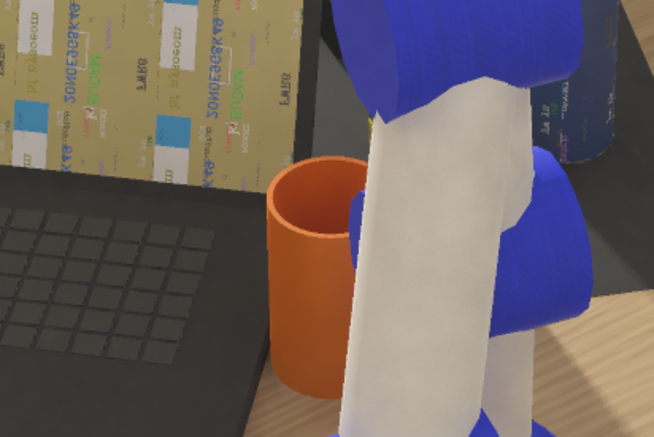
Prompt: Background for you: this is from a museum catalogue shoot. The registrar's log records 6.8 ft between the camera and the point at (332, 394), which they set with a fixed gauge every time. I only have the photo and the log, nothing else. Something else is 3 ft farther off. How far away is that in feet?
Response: 9.8 ft

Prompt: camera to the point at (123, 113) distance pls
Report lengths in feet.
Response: 7.1 ft

